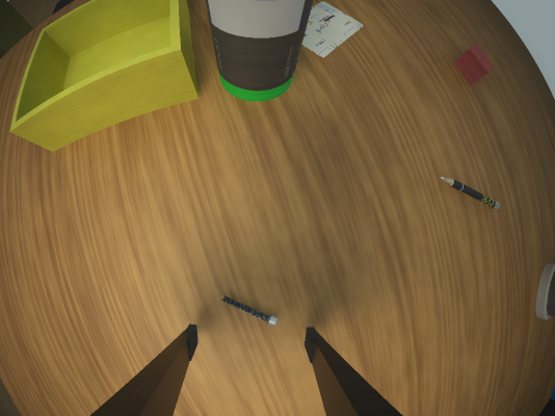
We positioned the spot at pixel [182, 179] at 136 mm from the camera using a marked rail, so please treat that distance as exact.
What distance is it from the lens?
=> 136 mm
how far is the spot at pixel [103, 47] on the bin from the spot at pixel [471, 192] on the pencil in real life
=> Roughly 340 mm
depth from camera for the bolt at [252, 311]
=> Roughly 126 mm
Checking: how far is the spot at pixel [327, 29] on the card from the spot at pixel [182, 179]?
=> Roughly 172 mm
